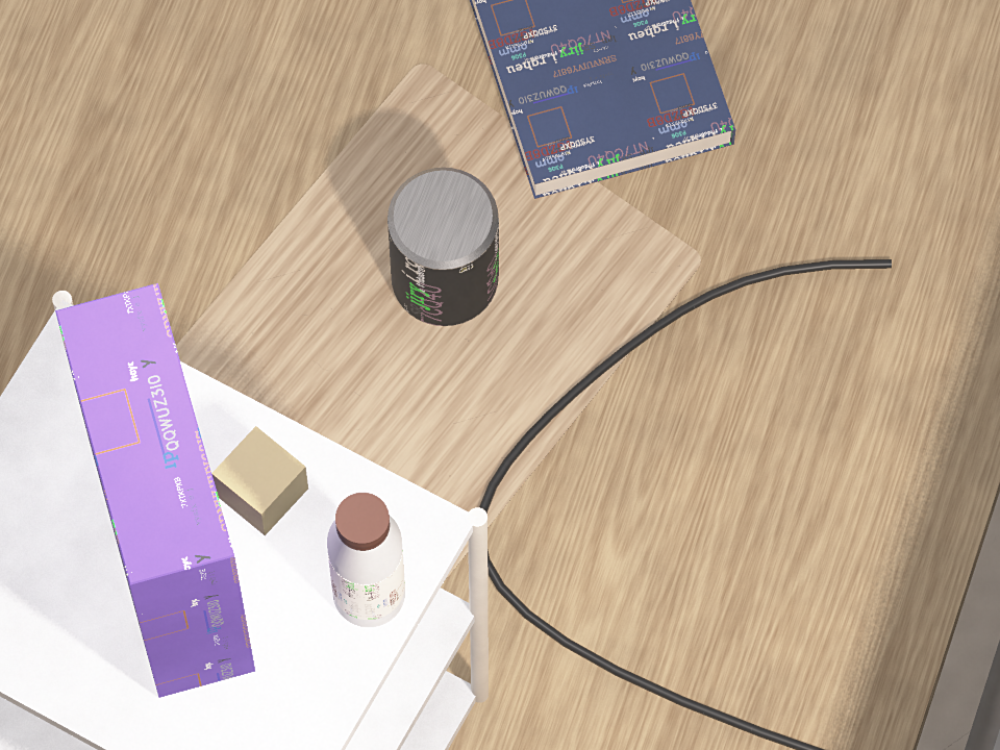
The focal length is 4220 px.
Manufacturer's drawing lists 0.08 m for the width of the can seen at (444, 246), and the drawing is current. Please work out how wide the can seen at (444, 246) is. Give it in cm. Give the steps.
Actual size ≈ 8.0 cm, as given
There's nothing to calculate: the width is 8.0 cm.
